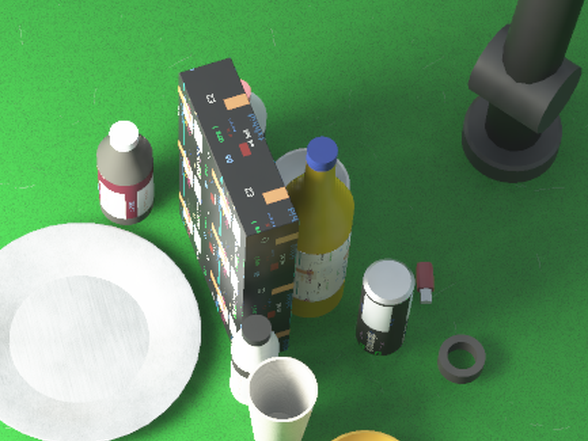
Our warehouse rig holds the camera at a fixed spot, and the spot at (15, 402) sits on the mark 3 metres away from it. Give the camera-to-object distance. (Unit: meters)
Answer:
3 metres.
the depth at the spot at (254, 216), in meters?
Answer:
About 2.76 metres.
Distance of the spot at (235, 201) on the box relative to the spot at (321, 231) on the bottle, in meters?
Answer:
About 0.16 metres.
